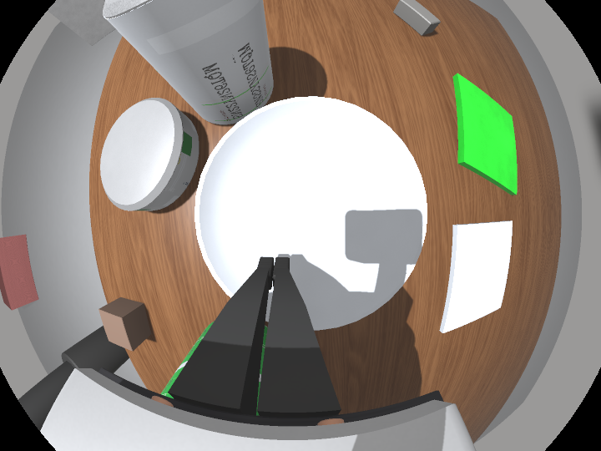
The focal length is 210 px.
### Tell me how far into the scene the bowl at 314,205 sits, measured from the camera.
14.2 cm

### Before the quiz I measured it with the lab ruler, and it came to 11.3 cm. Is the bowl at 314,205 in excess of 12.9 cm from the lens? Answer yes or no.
no

